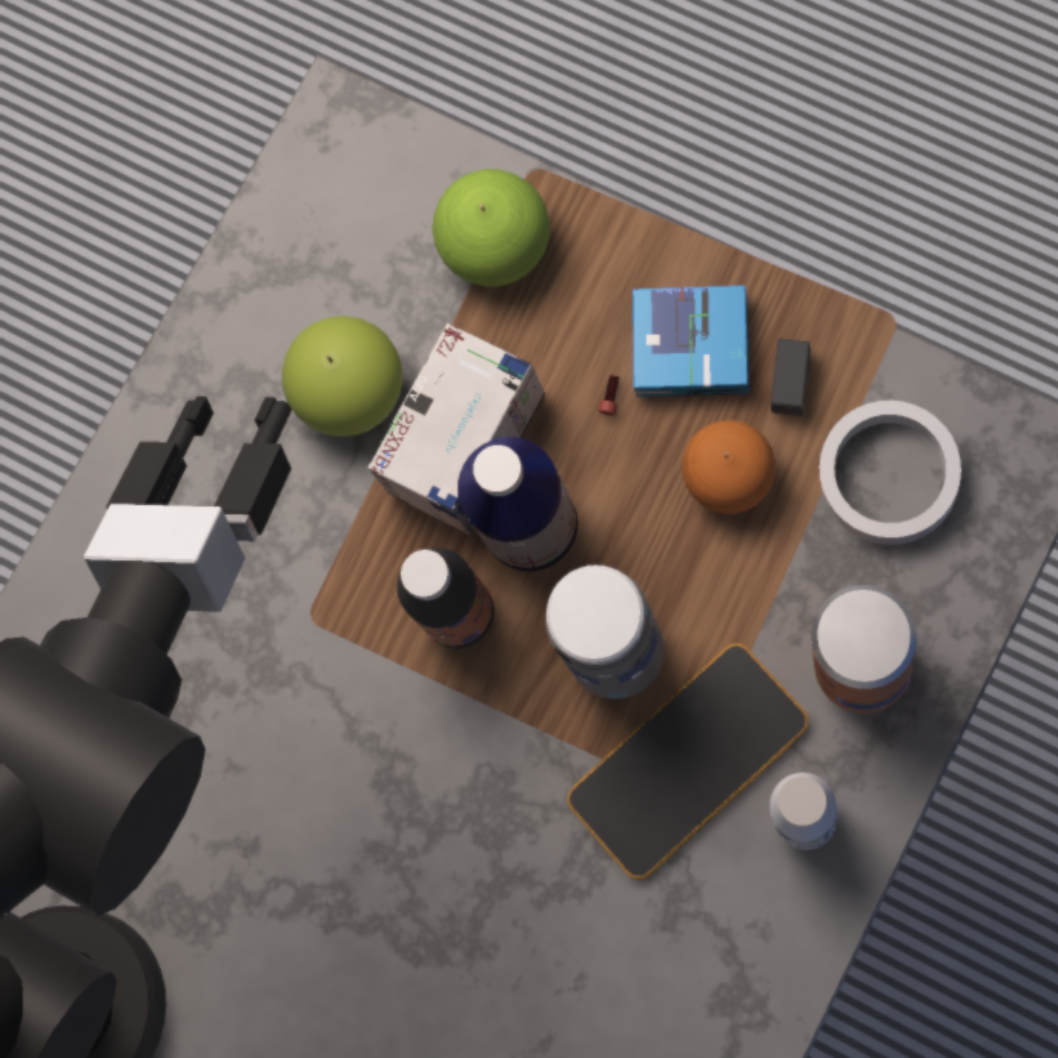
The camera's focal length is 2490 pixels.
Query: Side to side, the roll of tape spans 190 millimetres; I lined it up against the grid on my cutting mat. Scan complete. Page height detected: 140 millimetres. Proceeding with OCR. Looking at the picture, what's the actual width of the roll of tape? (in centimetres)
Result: You said it's 19 cm.
